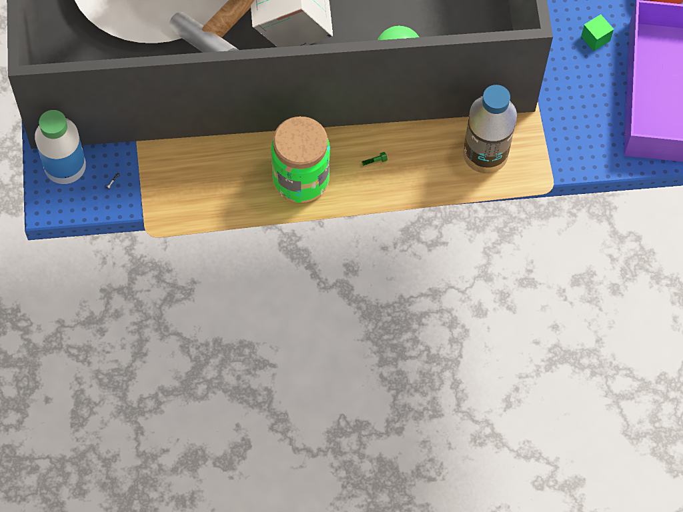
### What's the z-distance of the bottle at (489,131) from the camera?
1.95 m.

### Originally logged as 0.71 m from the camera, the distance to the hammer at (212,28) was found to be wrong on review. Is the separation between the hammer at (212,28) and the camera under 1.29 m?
No.

